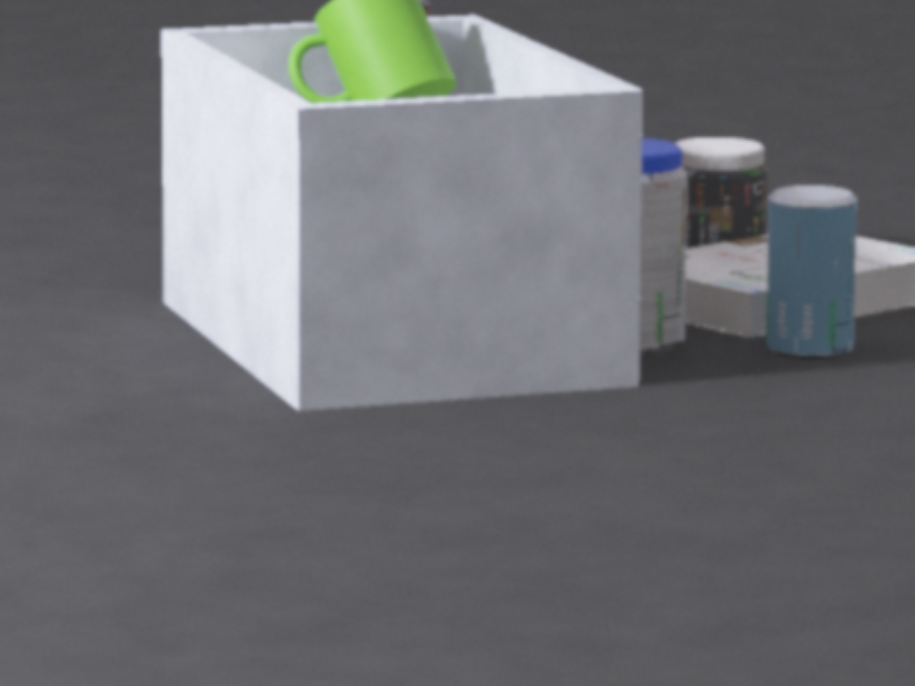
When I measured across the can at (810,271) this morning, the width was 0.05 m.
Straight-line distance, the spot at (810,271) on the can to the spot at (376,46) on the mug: 0.3 m.
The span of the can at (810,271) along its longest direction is 0.1 m.
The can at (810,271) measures 0.05 m across.
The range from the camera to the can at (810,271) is 2.55 m.
